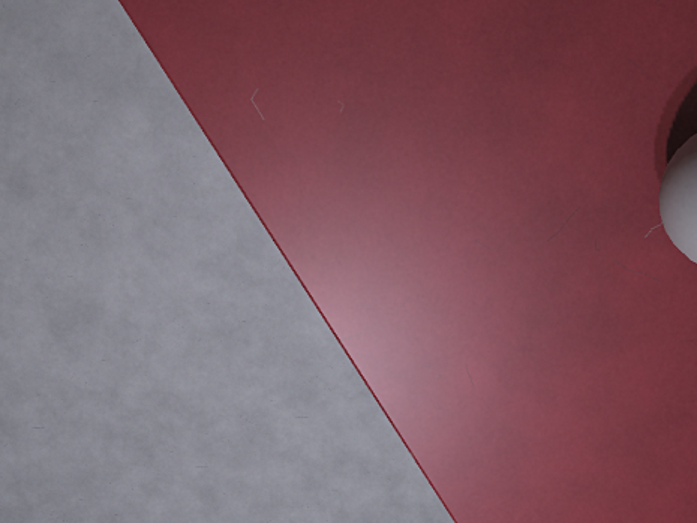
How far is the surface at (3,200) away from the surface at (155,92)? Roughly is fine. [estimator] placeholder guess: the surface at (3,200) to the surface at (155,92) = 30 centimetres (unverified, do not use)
29 centimetres.
